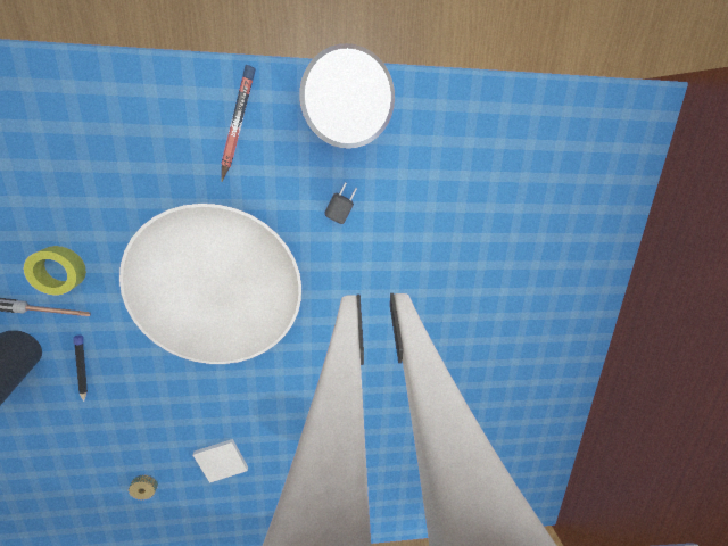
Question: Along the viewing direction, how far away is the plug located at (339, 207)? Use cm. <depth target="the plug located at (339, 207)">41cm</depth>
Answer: 41 cm.

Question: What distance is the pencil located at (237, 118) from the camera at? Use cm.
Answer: Roughly 37.6 cm.

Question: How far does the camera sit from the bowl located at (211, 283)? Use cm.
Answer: Roughly 43.7 cm.

